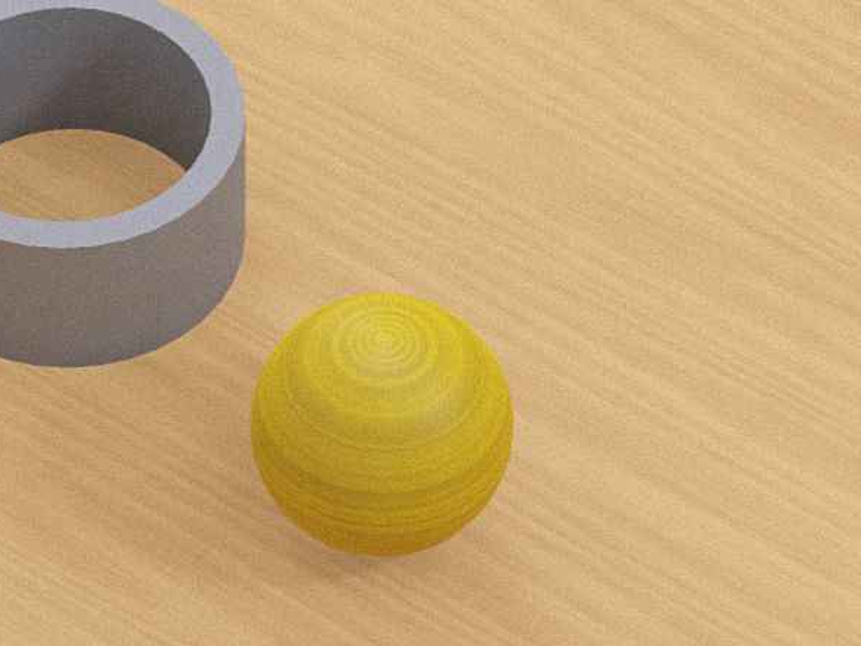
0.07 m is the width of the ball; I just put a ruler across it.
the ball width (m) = 0.07
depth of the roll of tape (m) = 1.47
